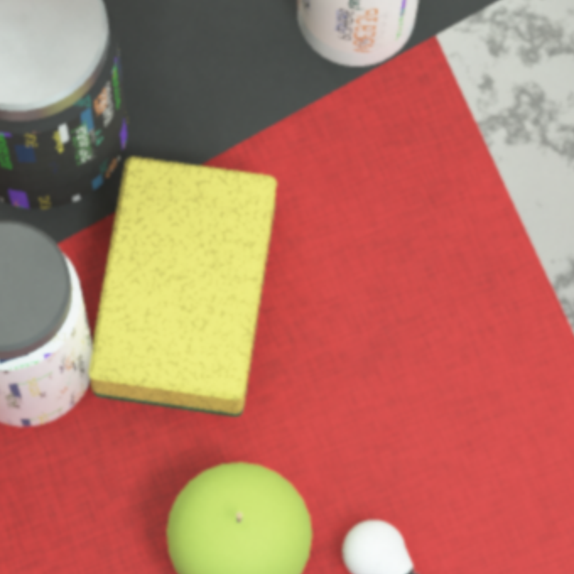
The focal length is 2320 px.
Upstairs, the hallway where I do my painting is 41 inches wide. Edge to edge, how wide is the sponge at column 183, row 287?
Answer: 2.6 inches
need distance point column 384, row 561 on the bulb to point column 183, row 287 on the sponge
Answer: 5.8 inches
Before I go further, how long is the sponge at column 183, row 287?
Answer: 4.2 inches
